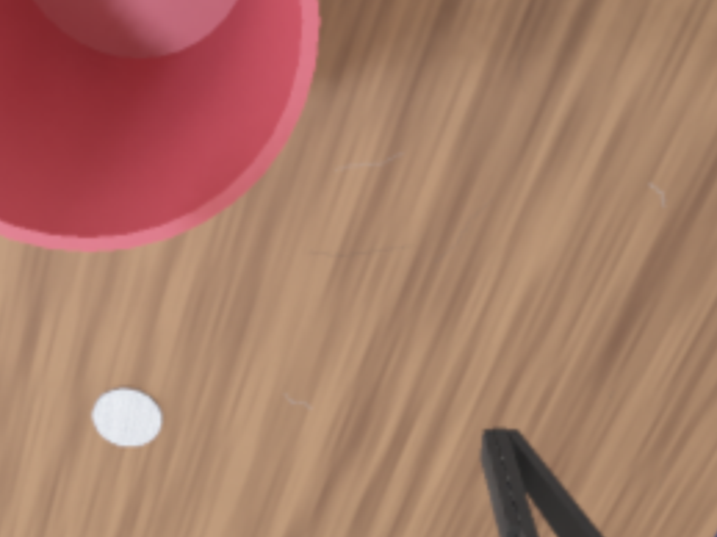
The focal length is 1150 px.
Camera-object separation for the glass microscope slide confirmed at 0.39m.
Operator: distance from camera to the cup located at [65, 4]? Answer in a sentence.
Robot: In camera coordinates, the cup located at [65, 4] has a depth of 0.281m.
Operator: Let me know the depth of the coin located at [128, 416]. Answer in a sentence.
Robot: The distance from the camera to the coin located at [128, 416] is 0.338m.
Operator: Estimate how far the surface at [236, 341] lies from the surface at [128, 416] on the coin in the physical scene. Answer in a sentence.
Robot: Measured in 3D, the distance from the surface at [128, 416] on the coin to the surface at [236, 341] is 0.041m.
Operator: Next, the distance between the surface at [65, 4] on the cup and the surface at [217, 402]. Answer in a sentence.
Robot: The direct distance between the surface at [65, 4] on the cup and the surface at [217, 402] works out to 0.123m.
